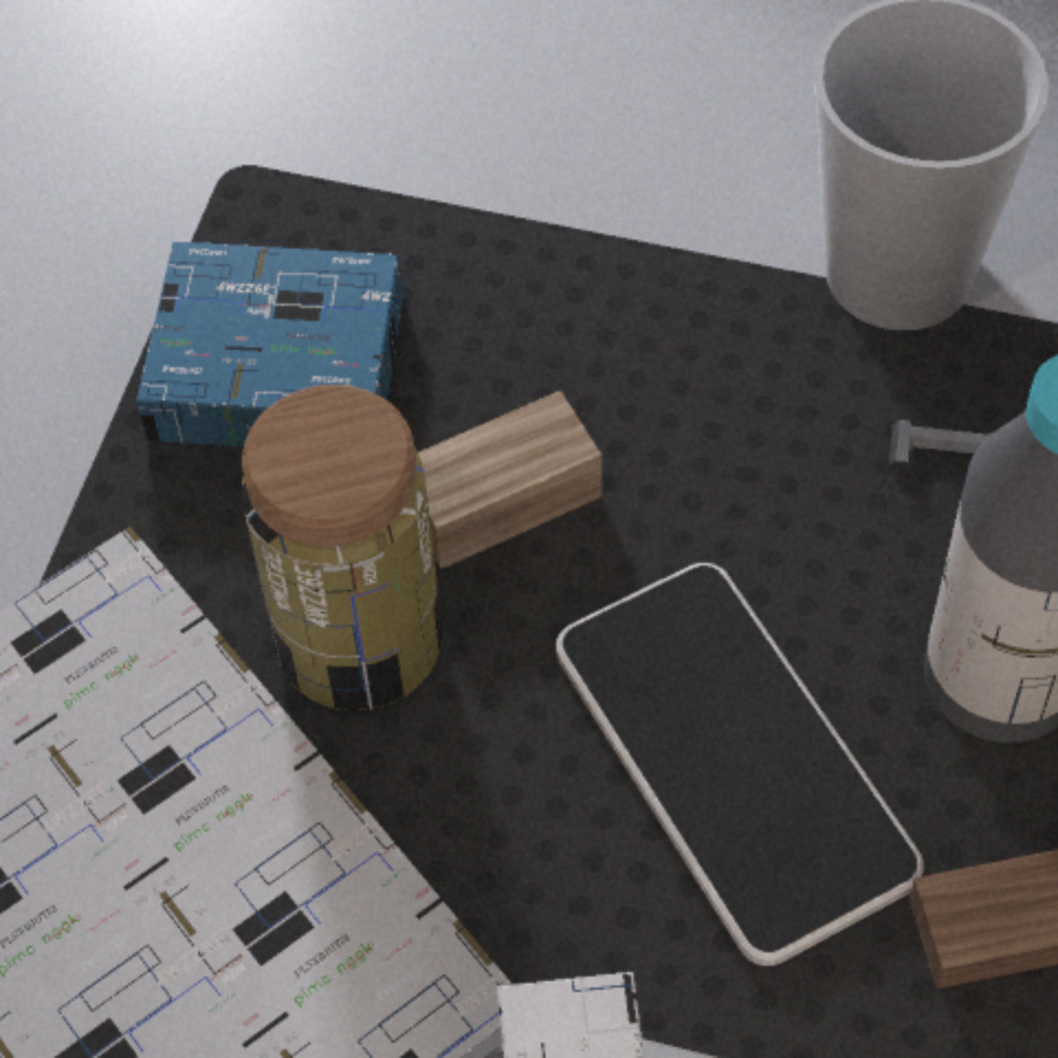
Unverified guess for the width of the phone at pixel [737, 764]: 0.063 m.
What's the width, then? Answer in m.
Roughly 0.07 m
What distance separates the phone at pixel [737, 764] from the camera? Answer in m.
Roughly 0.839 m
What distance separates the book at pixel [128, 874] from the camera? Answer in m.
Roughly 0.806 m
